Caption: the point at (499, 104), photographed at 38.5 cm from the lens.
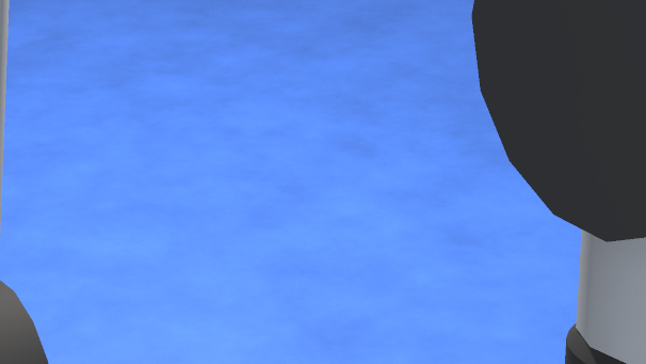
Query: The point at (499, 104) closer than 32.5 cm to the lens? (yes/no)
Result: No
